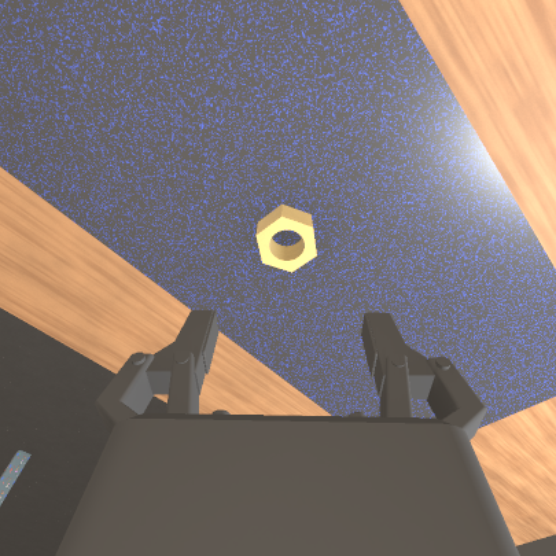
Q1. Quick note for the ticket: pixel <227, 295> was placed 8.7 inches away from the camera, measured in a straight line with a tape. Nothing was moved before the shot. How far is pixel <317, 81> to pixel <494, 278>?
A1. 6 inches

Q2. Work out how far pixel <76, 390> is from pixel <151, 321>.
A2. 49.4 inches

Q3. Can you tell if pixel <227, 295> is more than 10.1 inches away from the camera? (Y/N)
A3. N

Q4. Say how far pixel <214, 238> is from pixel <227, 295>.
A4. 1.6 inches

